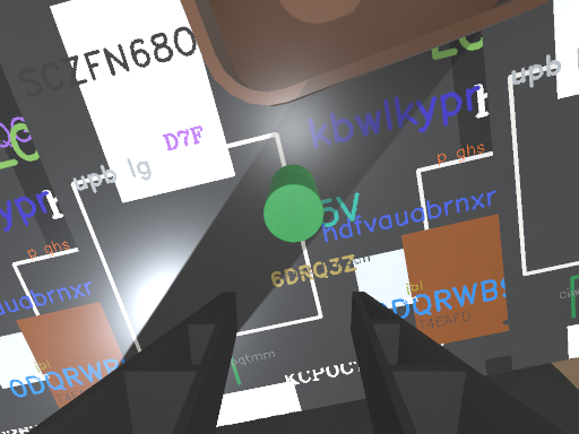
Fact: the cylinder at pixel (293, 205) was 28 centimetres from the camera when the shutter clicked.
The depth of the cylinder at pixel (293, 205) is 28 centimetres.
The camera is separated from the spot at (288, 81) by 34.8 centimetres.
